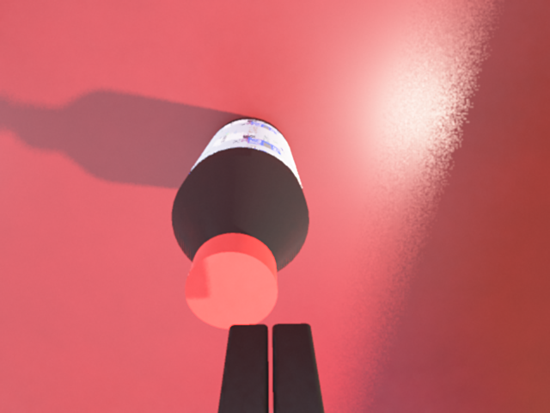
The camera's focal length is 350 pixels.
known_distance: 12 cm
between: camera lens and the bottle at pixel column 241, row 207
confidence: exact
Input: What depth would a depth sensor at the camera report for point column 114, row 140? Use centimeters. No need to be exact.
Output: 24 cm
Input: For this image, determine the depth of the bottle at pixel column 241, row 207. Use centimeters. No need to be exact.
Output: 12 cm
